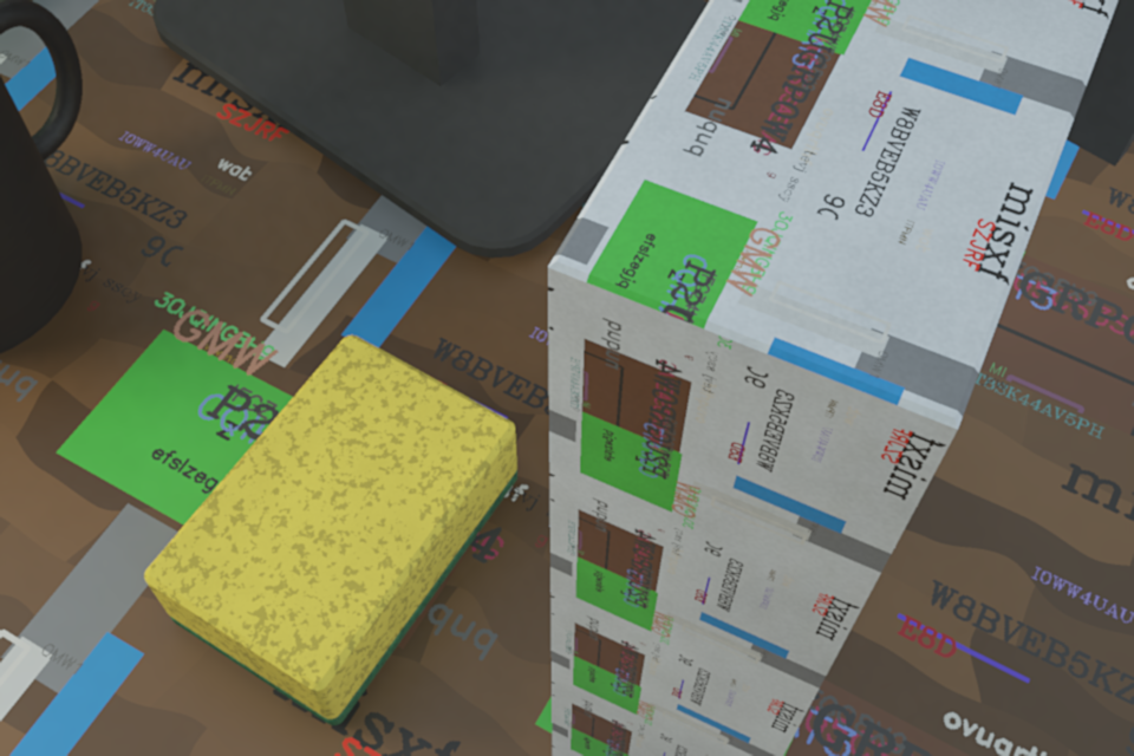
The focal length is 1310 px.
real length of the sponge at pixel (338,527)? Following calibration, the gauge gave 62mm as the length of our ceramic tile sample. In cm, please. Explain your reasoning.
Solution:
Distance ≈ 43.0 cm
Edge pixels: (233, 661), (435, 381)
Apparent span = √((435 - 233)² + (661 - 381)²) = 345 px
True span = distance · apparent span / focal length = 43.0 · 345 / 1310 = 11.3 cm
